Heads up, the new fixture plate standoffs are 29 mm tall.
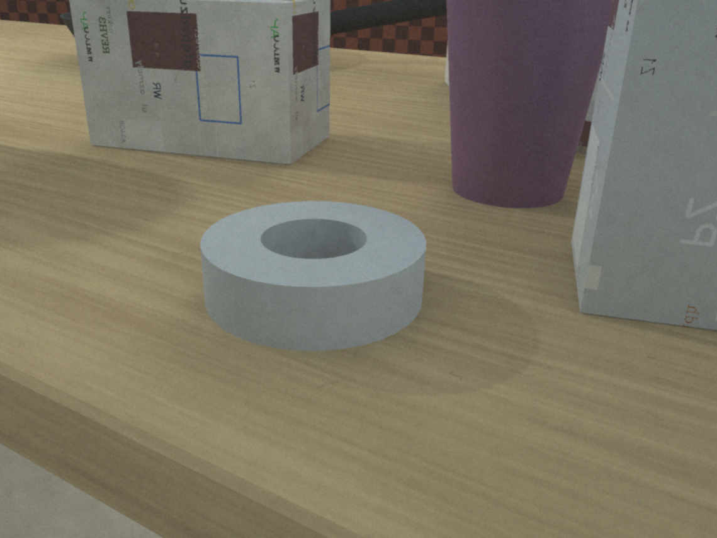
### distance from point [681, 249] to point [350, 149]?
216 mm

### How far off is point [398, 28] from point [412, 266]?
2966 mm

